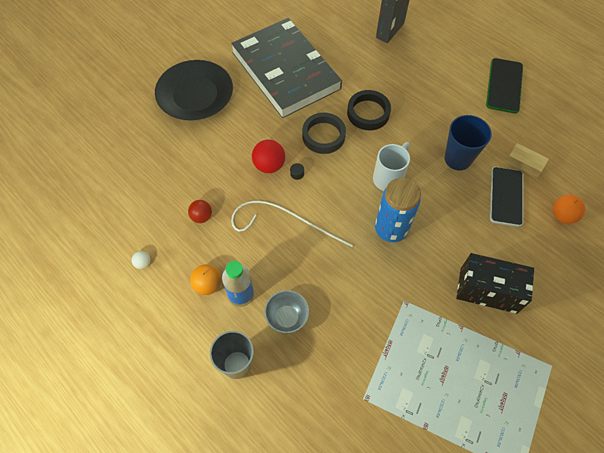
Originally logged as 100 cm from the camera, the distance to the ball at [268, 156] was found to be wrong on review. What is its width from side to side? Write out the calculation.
Distance ≈ 118.1 cm
Edge pixels: (251, 156), (285, 156)
Size in pixels = 285 - 251 = 34 px
Focal length ≈ 550 px
Real size = distance * size in pixels / focal length = 118.1 * 34 / 550 = 7.3 cm
